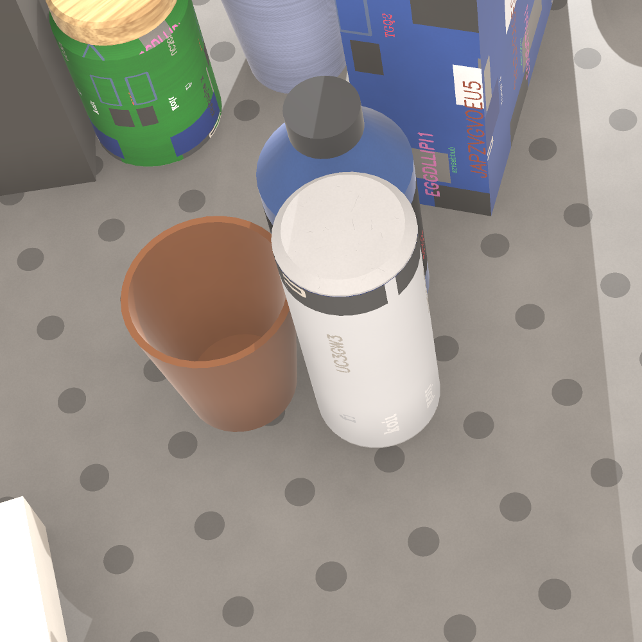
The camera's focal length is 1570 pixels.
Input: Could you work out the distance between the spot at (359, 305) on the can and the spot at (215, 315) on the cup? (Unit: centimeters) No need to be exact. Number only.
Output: 14
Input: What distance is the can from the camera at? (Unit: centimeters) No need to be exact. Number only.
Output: 56
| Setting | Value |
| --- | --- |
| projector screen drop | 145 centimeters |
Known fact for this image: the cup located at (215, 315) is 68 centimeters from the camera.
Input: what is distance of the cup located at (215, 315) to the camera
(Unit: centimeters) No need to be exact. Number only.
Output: 68
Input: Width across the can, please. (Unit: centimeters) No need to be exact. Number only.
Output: 5
